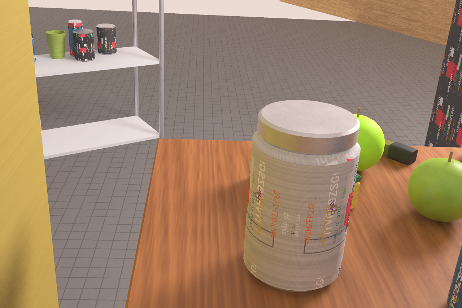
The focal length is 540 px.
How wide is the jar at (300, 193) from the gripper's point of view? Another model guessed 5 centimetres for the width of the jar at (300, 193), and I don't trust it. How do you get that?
Depth ≈ 37.9 cm
Endpoints: (248, 188), (351, 203)
Apparent size = √((351 − 248)² + (203 − 188)²) = 104 px
True size = depth × apparent size ÷ focal length = 37.9 × 104 ÷ 540 = 7.3 cm
